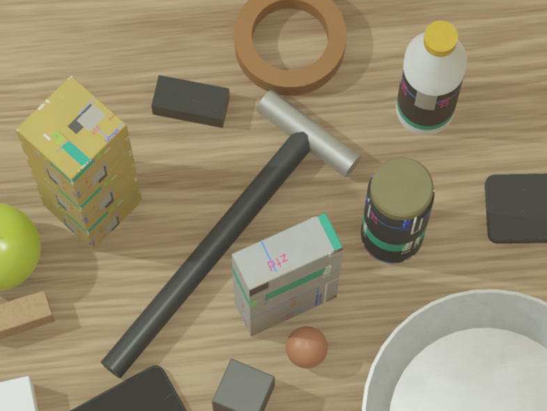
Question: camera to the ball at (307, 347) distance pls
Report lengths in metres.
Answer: 1.79 m

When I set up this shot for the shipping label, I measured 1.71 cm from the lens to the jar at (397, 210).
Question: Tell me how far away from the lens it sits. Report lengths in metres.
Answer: 1.71 cm can't be right. It looks like about 1.71 m.

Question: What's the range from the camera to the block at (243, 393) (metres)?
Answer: 1.77 m

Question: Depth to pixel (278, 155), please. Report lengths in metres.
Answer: 1.86 m

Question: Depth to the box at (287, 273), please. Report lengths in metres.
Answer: 1.67 m

